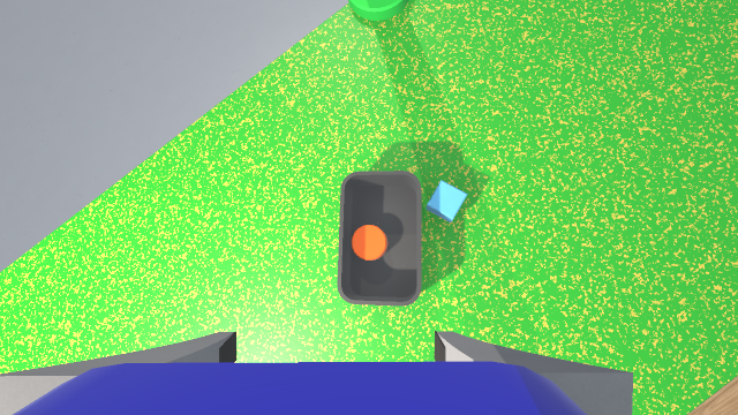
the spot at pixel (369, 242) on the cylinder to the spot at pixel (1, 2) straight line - 204.9 cm.
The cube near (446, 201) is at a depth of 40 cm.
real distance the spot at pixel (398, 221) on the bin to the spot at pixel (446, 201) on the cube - 6.8 cm.
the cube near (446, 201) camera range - 40 cm.
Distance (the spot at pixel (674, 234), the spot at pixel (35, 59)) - 204.6 cm.
